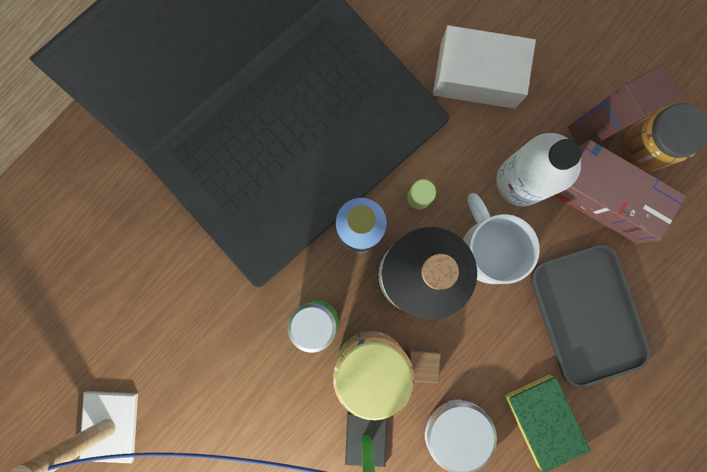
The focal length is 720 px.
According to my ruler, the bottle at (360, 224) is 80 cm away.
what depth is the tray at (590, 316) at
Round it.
96 cm.
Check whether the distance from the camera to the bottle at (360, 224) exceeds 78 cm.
Yes.
